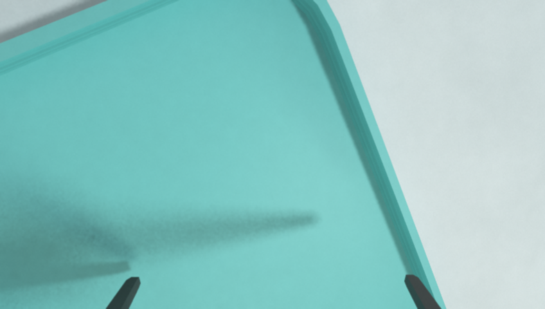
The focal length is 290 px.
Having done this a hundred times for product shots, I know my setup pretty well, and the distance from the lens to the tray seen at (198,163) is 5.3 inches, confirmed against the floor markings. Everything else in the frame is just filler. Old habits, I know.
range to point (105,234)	5 inches
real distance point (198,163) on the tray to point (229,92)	1.4 inches
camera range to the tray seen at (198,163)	5.3 inches
